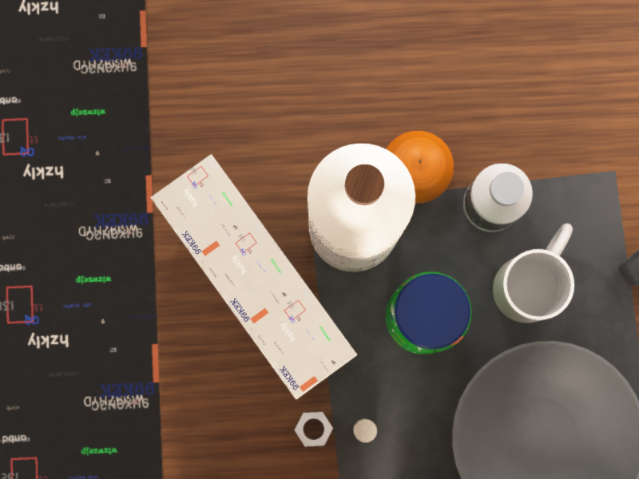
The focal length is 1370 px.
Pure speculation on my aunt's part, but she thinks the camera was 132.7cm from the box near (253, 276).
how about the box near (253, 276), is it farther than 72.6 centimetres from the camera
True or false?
true

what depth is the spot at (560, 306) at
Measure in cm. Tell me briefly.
In camera coordinates, the spot at (560, 306) has a depth of 128.3 centimetres.

